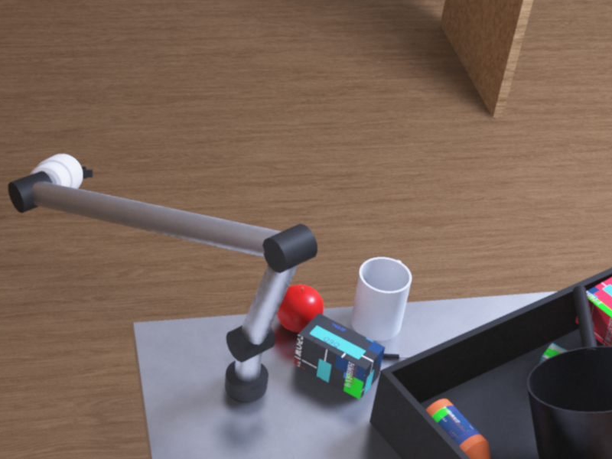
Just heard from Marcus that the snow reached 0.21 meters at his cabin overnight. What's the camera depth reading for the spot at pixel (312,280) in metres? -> approx. 2.99 meters
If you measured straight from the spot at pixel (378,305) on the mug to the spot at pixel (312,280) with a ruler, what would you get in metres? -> approx. 1.11 meters
